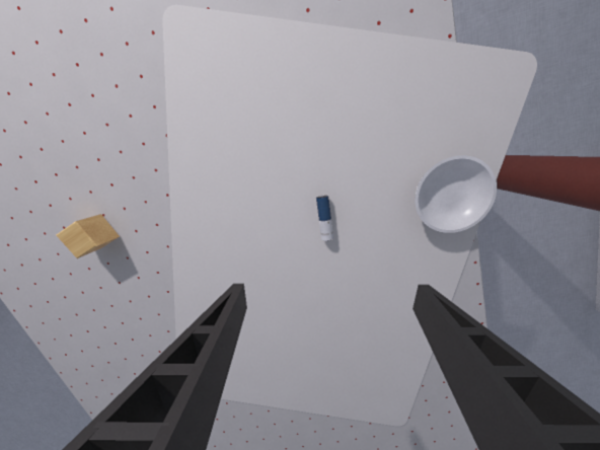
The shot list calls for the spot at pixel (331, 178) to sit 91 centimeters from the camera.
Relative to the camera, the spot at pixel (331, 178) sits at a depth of 26.2 centimeters.
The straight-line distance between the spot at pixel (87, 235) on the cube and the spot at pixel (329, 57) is 32.2 centimeters.
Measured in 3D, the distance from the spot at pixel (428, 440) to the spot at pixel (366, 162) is 44.7 centimeters.
